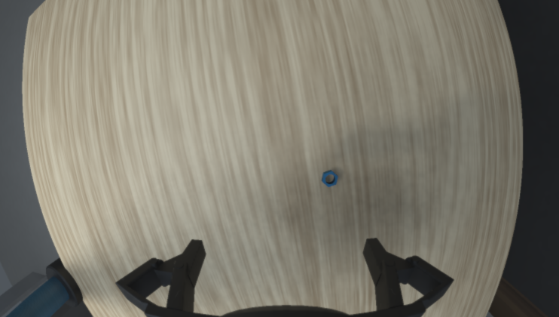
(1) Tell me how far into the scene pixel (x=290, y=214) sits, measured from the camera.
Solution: ~0.212m
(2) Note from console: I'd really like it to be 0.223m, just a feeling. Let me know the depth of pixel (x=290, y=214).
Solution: ~0.212m
